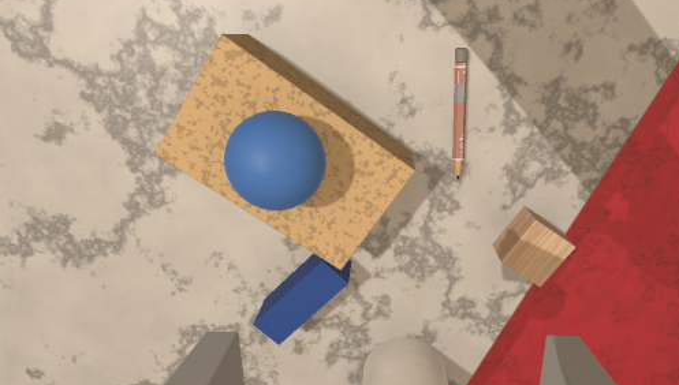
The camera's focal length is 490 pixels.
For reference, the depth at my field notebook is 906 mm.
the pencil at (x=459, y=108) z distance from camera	350 mm
